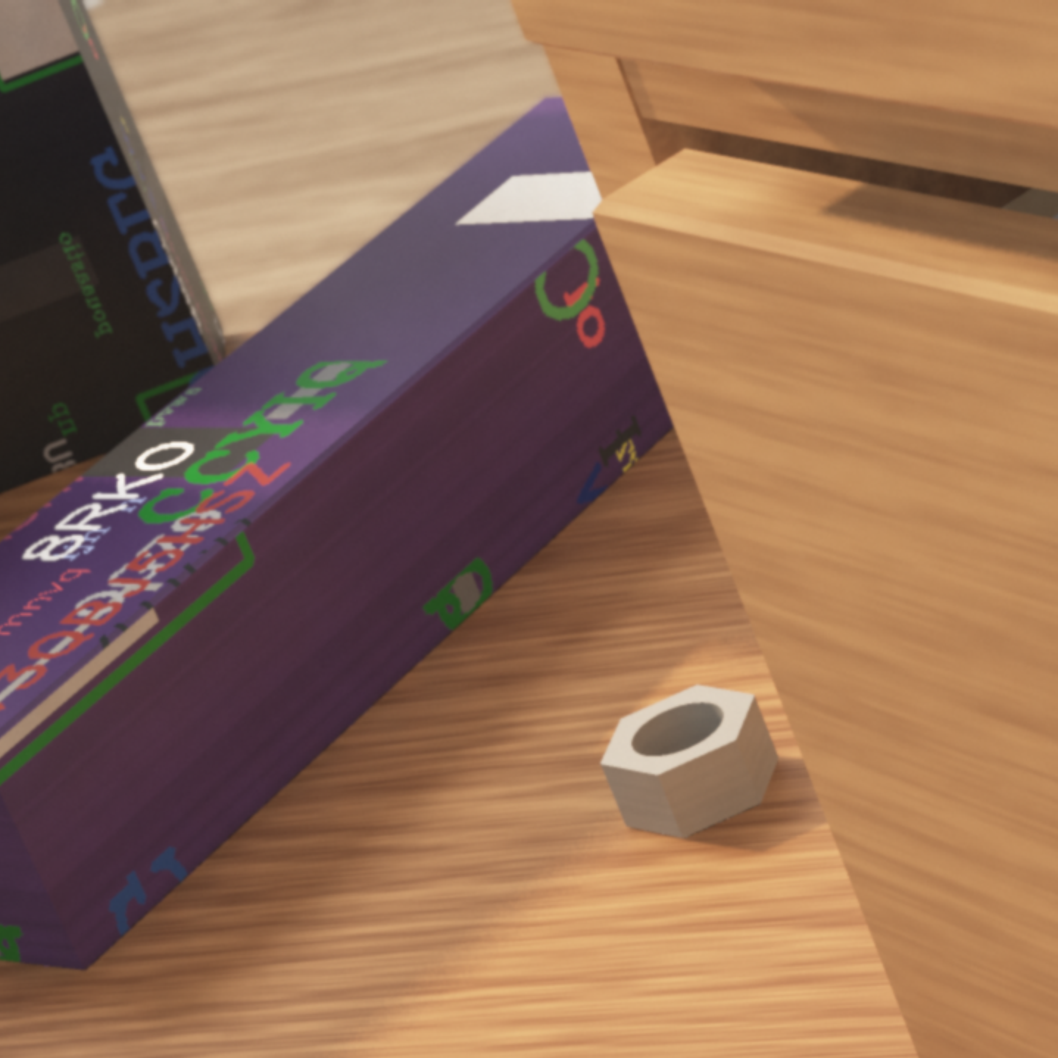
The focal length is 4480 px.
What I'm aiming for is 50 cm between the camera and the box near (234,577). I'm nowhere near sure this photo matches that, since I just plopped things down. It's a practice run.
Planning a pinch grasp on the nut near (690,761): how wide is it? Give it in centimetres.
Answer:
Approximately 2.2 cm
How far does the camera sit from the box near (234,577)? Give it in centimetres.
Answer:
Approximately 62.9 cm
